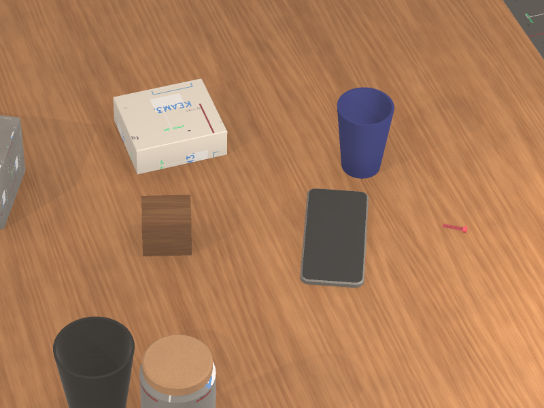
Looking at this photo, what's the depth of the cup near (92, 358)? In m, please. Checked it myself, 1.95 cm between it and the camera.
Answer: I think there's been a mix-up: it looks like 1.95 metres, not 1.95 cm.
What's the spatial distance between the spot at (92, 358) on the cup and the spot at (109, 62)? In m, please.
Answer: about 0.54 metres
